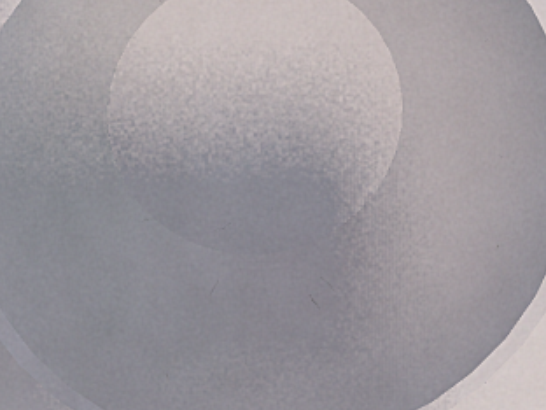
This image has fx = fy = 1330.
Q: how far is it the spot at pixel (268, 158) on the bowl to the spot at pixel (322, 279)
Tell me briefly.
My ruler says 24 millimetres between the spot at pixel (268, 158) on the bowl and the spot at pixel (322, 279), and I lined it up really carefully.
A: Using the given value, 24 millimetres.
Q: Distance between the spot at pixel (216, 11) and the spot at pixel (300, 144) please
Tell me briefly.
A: I get 28 millimetres.
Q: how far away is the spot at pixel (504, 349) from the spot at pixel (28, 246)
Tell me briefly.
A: I get 79 millimetres.
